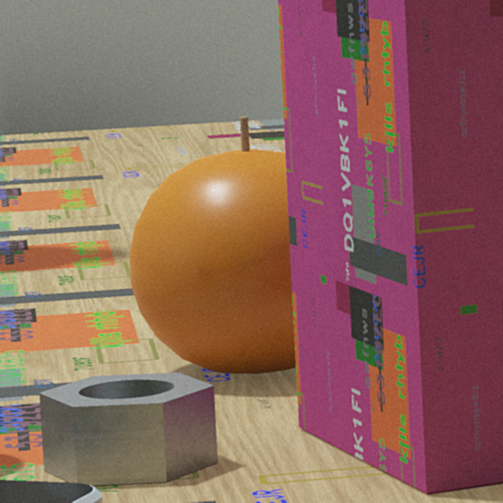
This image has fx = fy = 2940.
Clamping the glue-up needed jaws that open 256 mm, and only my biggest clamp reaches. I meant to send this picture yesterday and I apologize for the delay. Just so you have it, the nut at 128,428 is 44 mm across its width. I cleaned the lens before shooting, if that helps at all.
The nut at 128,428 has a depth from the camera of 734 mm.
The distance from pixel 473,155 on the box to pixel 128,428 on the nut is 113 mm.
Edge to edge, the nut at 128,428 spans 44 mm.
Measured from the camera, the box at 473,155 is 709 mm away.
